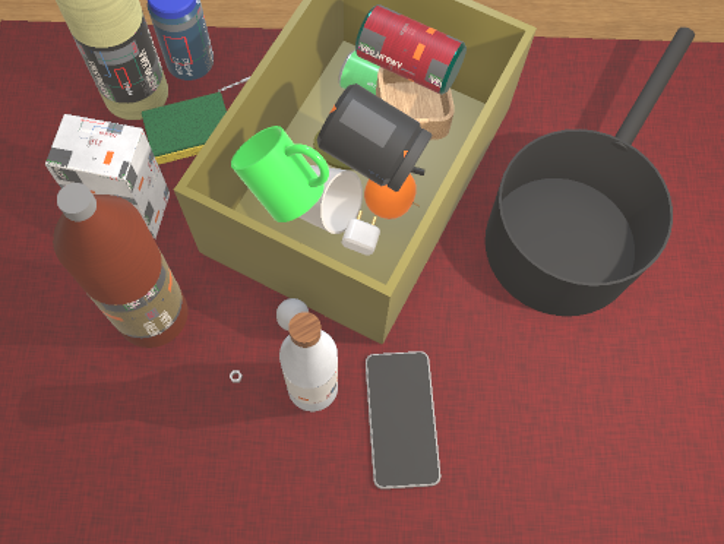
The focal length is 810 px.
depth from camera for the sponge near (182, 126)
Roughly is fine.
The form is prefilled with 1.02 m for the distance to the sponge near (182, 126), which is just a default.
Measured from the camera, the sponge near (182, 126) is 1.06 m away.
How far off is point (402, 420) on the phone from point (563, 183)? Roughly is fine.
Between point (402, 420) on the phone and point (563, 183), the distance is 0.38 m.
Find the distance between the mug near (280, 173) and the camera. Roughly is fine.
The camera is separated from the mug near (280, 173) by 0.88 m.
